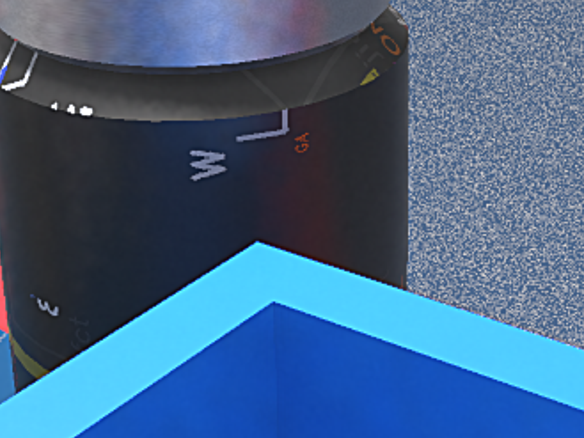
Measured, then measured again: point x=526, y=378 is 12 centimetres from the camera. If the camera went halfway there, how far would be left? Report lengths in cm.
That would be 6 centimetres.
